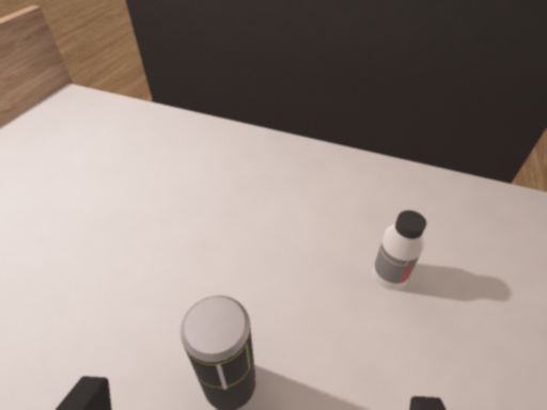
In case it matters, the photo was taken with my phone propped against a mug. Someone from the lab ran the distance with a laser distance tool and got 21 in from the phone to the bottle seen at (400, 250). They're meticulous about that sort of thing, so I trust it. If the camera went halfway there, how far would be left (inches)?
10.5
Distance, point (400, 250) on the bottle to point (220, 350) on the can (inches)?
12.1
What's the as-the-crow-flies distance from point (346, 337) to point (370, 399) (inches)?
3.4
